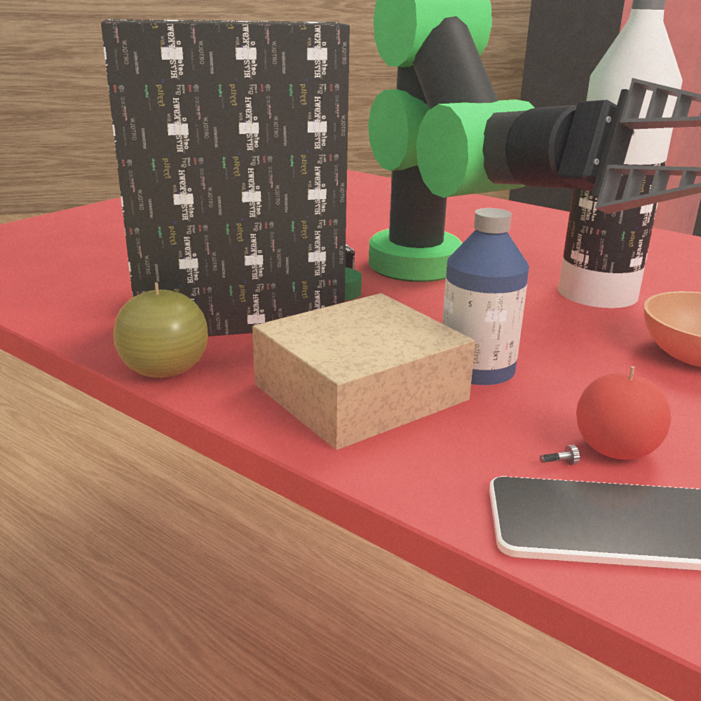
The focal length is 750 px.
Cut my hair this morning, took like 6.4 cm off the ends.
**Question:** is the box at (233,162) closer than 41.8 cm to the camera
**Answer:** no

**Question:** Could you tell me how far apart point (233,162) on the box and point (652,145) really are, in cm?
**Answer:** 41.2

